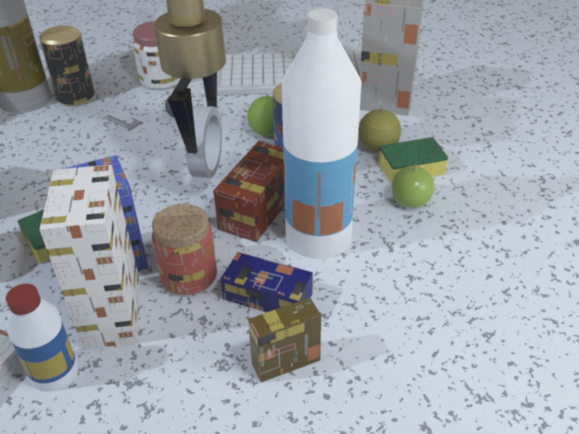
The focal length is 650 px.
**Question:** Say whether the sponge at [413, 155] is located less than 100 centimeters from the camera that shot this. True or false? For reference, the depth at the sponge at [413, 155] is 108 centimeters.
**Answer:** false

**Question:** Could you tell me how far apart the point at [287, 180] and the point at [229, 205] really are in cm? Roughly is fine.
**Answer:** 11 centimeters

